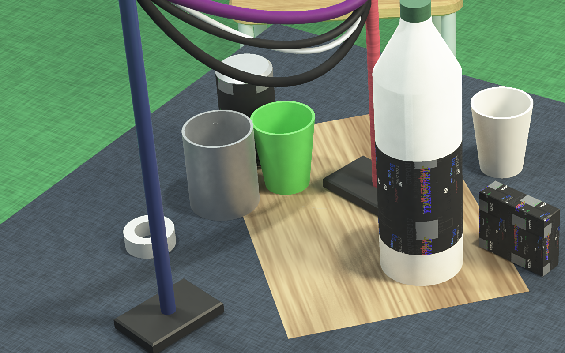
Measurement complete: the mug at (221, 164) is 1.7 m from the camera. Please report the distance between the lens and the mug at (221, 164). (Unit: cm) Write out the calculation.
Depth = 170.0 cm (from the question)
Answer: 170.0 cm
